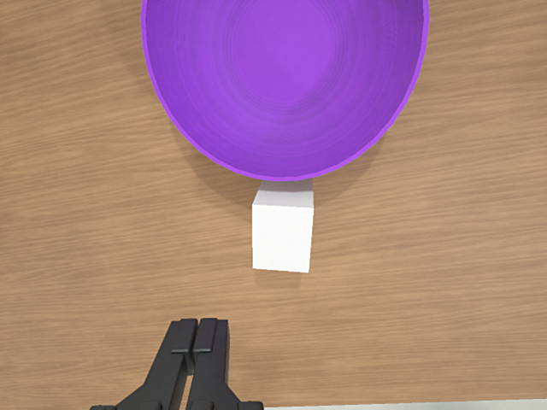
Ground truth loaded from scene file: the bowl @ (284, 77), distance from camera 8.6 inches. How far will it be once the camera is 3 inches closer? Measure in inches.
5.6 inches
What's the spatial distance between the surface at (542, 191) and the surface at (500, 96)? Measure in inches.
3.3 inches
